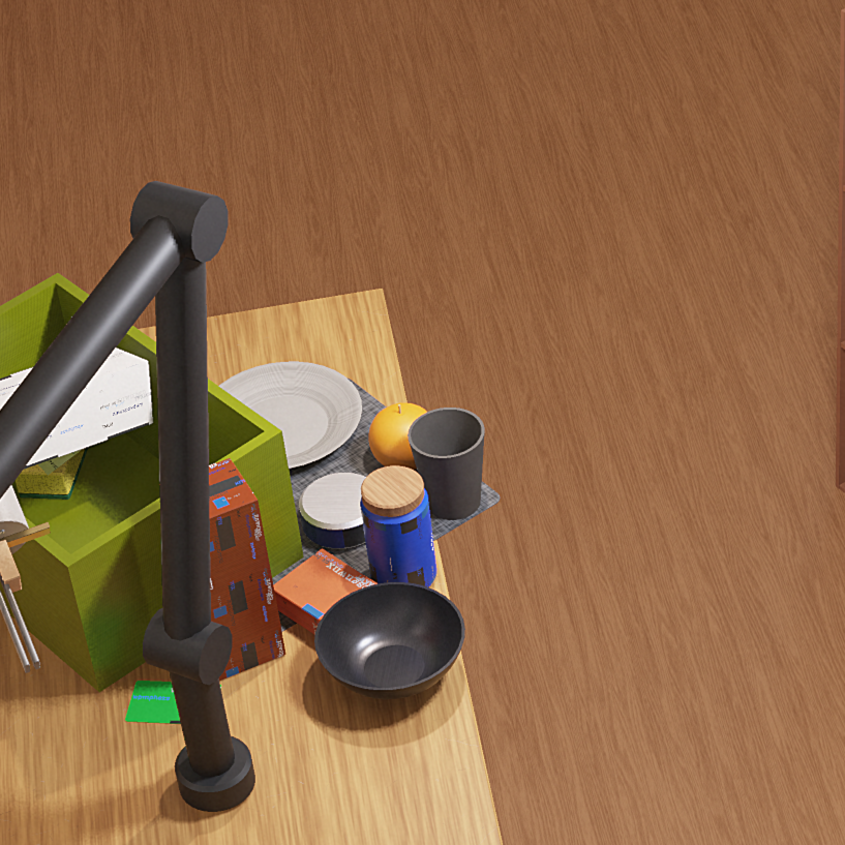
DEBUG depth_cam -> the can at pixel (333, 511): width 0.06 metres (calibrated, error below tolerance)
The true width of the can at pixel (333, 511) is 0.06 metres.
